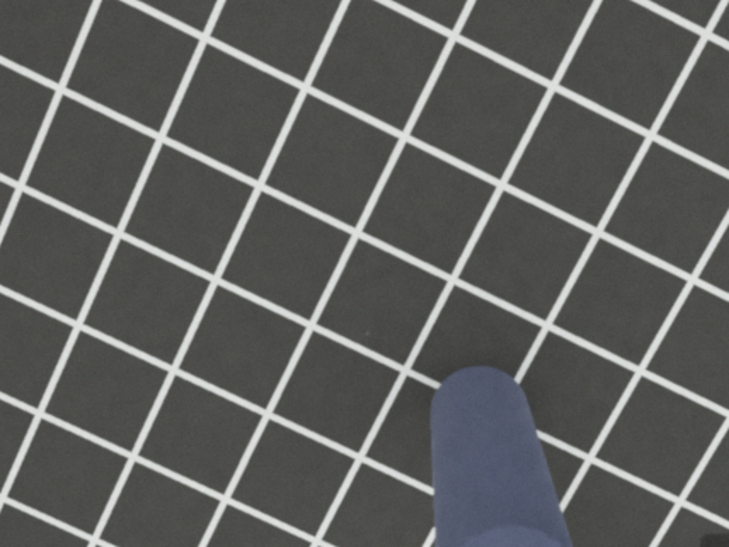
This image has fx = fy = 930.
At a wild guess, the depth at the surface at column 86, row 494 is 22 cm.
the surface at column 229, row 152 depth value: 25 cm.
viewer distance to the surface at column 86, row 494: 27 cm.
